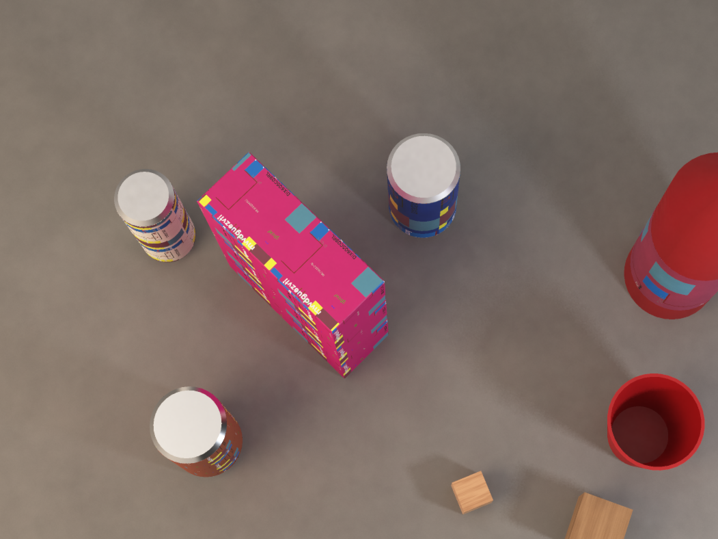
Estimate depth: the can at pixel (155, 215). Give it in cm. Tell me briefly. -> Maybe 121.7 cm.
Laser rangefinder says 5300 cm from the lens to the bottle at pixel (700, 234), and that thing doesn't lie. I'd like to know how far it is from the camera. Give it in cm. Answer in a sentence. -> 5300 cm can't be right. It looks like about 107.9 cm.
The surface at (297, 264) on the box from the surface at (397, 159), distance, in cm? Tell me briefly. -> About 17.3 cm.
